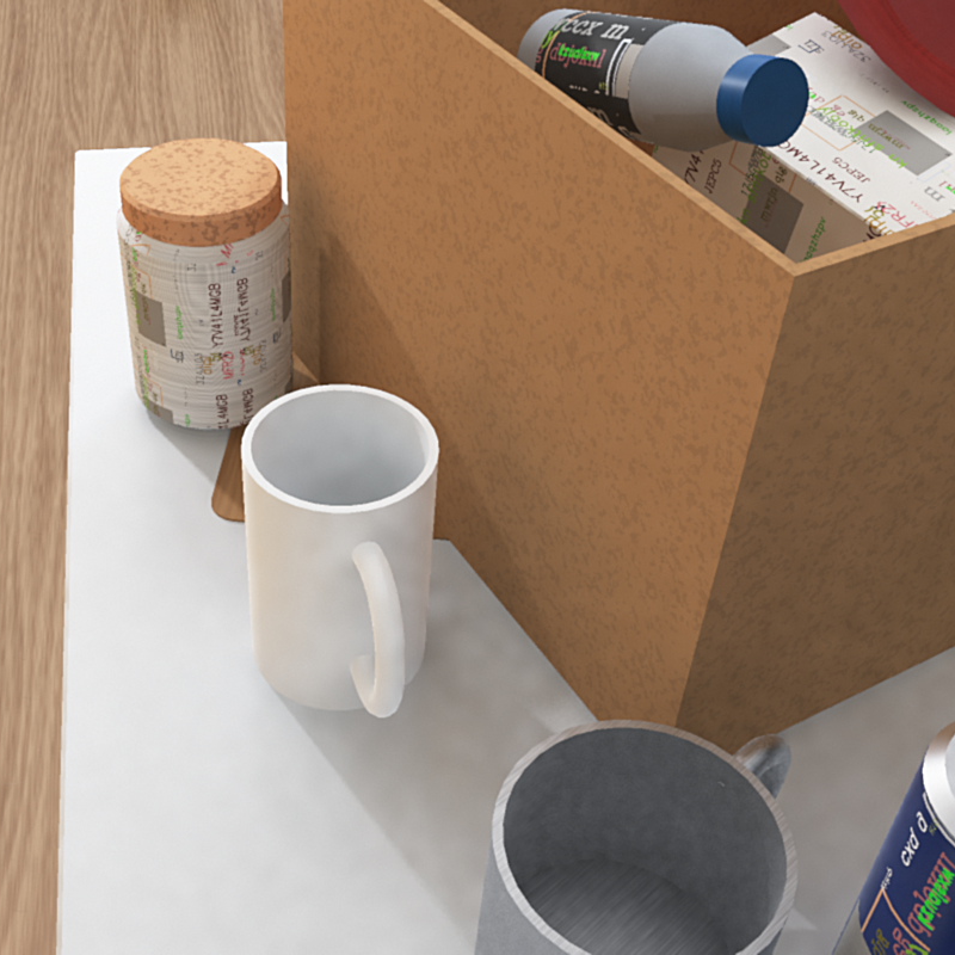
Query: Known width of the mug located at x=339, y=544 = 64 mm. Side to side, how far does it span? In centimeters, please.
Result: 6.4 cm
